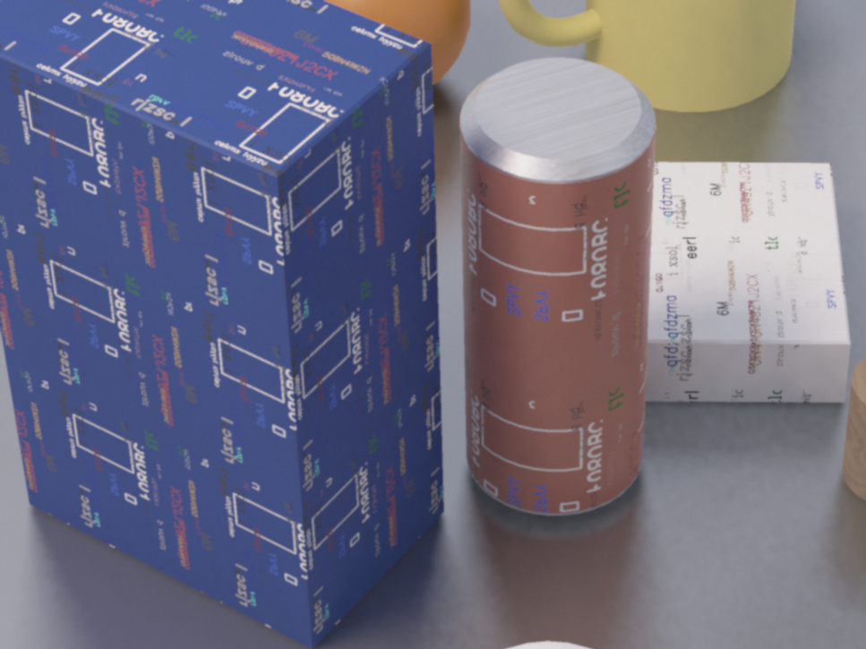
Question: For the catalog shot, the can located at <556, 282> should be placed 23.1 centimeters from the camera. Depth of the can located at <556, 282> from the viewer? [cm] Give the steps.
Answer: Physical size ≈ 5.2 cm
Opposite edges: (463, 286), (648, 286)
Size in pixels = 648 - 463 = 185 px
Focal length ≈ 2910 px
Distance from the camera = focal length · physical size / size in pixels = 2910 · 5.2 / 185 = 81.8 cm
